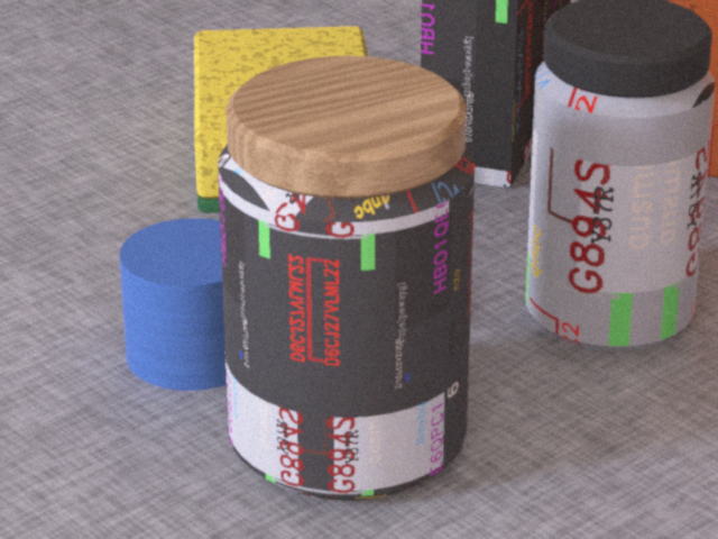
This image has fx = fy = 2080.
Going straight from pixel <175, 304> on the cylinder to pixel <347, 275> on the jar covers 104mm.
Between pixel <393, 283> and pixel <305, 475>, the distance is 74mm.
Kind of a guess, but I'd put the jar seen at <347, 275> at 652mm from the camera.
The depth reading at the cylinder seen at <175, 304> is 694mm.
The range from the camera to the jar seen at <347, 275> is 607mm.
